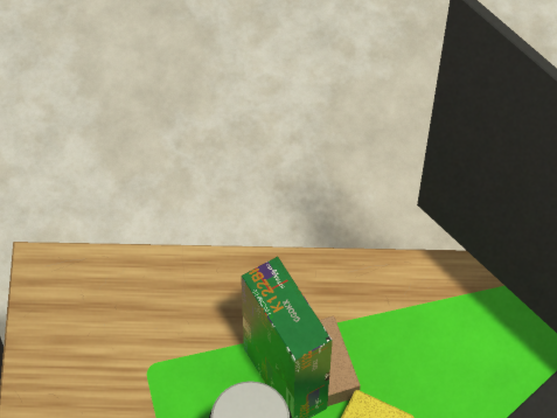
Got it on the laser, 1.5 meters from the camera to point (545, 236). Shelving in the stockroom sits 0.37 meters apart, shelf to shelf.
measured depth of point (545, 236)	1.5 meters
